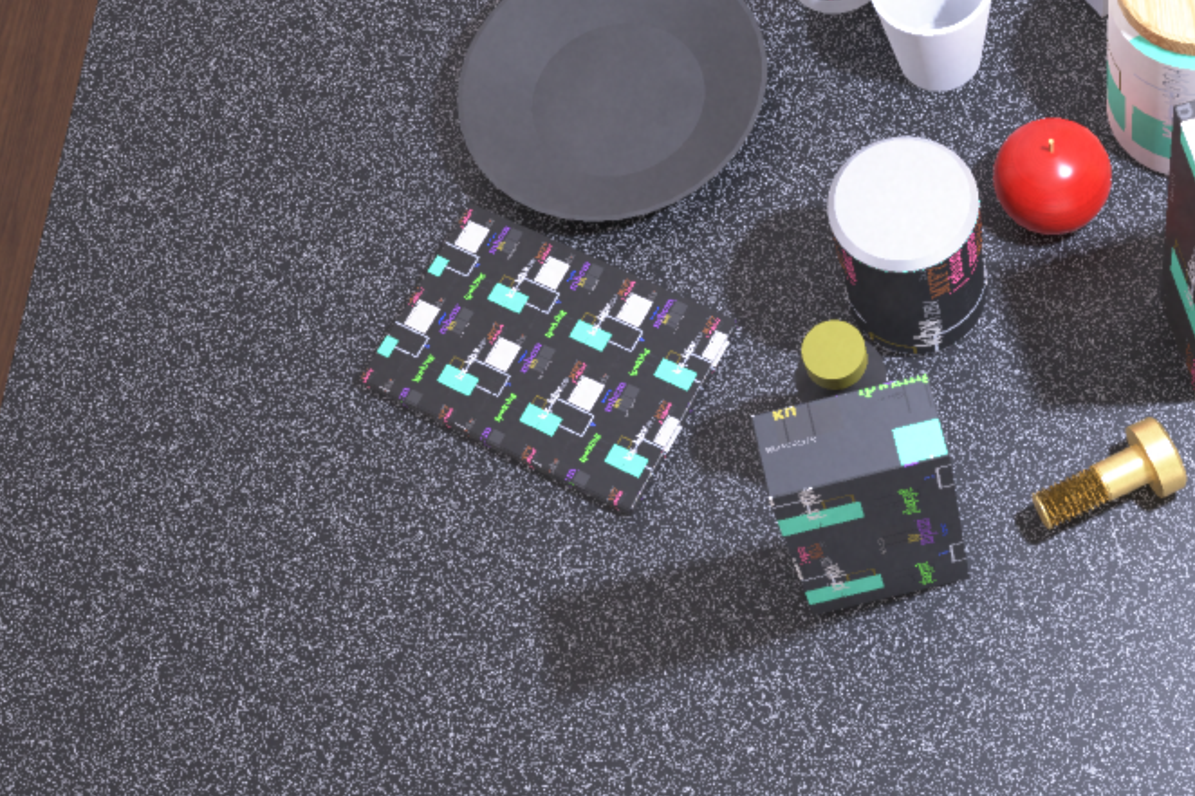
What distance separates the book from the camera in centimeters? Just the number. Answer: 113
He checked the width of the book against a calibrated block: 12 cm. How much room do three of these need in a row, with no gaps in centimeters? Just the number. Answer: 36
